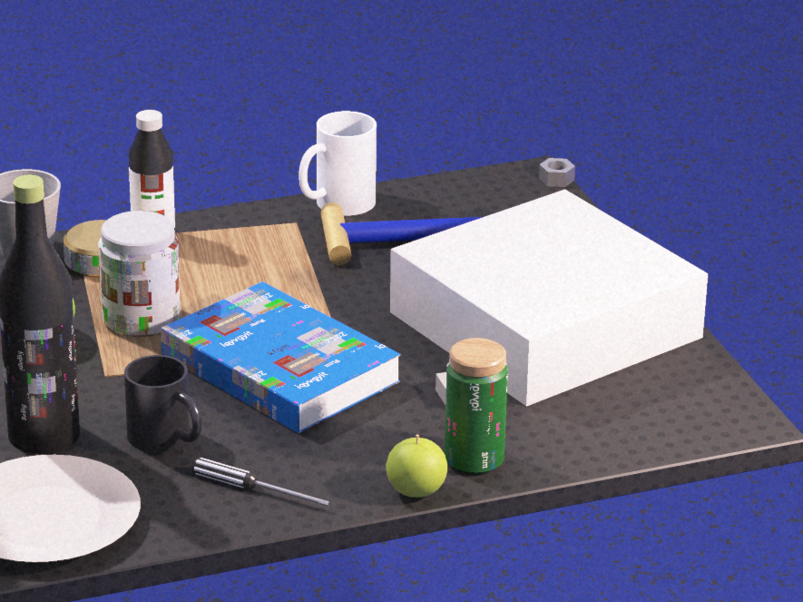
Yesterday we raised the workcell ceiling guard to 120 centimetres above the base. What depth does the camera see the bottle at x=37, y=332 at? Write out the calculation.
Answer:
Real size ≈ 7.4 cm
Endpoints: (0, 316), (72, 311)
Apparent size = √((72 - 0)² + (316 - 311)²) = 72 px
Focal length ≈ 2690 px
Depth = focal length · real size / apparent size = 2690 · 7.4 / 72 = 276.5 cm
